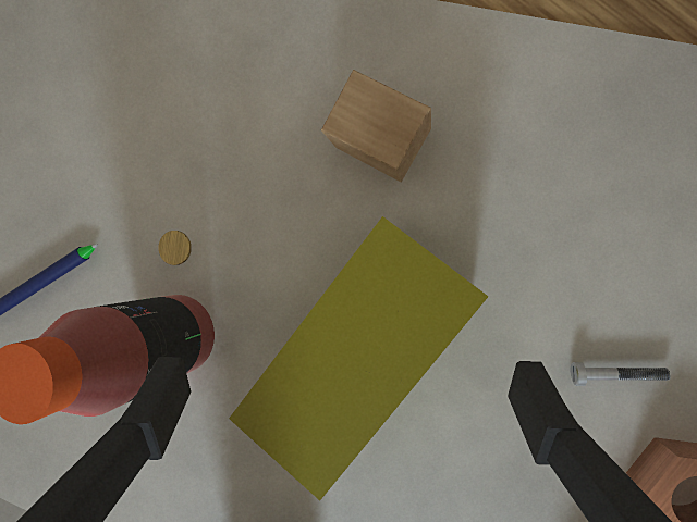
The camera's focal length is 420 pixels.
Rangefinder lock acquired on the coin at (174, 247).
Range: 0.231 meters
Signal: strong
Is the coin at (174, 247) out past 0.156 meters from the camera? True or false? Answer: True.
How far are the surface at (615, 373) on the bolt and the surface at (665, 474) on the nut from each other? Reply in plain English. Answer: The distance from the surface at (615, 373) on the bolt to the surface at (665, 474) on the nut is 0.042 meters.
